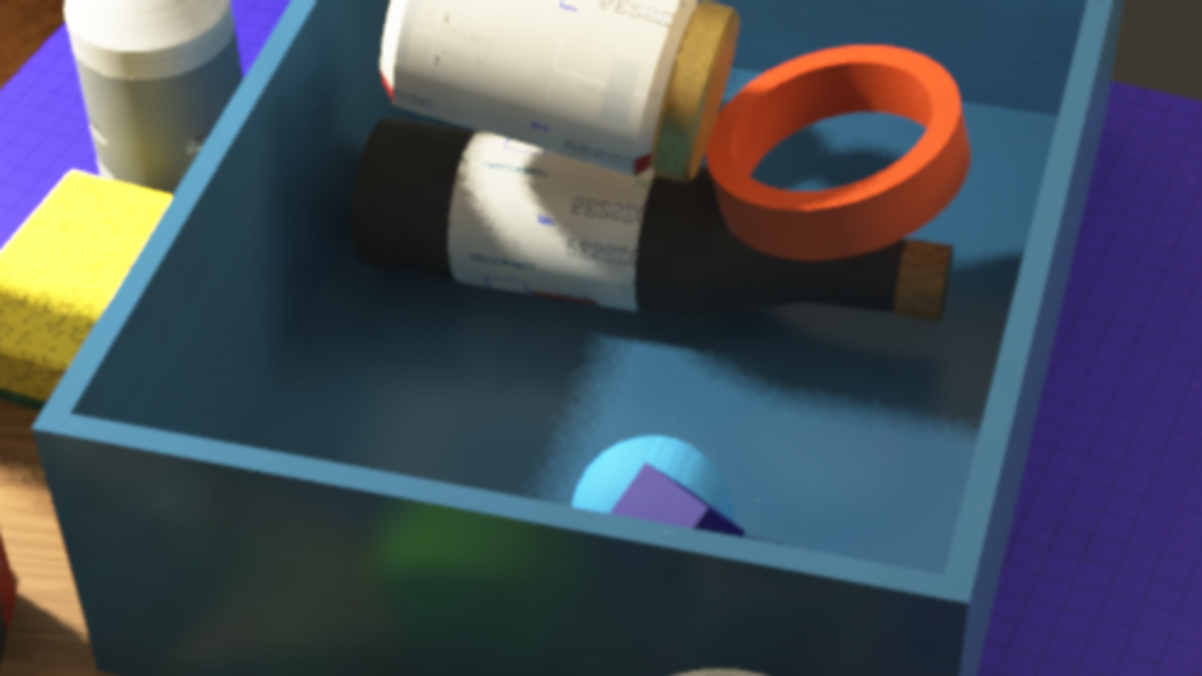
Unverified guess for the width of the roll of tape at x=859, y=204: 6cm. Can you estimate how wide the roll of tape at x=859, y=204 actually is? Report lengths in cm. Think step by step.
Depth ~ 91.2 cm
Endpoints: (715, 184), (964, 121)
Apparent size = sqrt((964 - 715)**2 + (184 - 121)**2) = 257 px
Focal length ~ 2500 px
Actual size = depth * apparent size / focal length = 91.2 * 257 / 2500 = 9.4 cm
